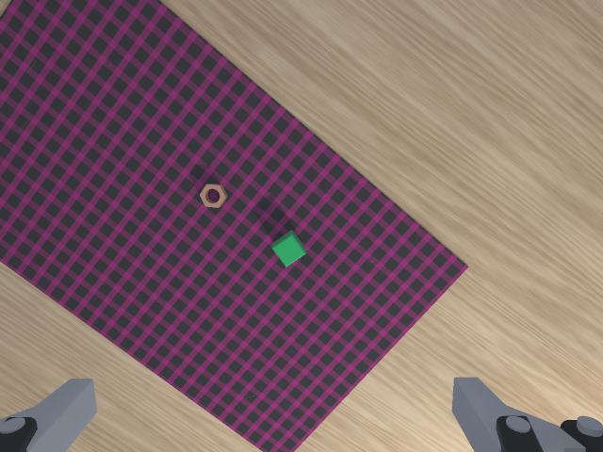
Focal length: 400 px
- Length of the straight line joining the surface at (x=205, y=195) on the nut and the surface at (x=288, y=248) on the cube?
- As the crow flies, the surface at (x=205, y=195) on the nut to the surface at (x=288, y=248) on the cube is 84 mm.
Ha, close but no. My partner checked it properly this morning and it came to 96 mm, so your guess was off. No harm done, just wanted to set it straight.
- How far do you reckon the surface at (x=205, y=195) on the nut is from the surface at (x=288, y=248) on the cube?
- Between the surface at (x=205, y=195) on the nut and the surface at (x=288, y=248) on the cube, the distance is 96 mm.
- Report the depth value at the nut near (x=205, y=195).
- The nut near (x=205, y=195) sits 389 mm from the camera.
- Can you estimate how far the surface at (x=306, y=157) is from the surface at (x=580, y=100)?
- Going straight from the surface at (x=580, y=100) to the surface at (x=306, y=157) covers 269 mm.
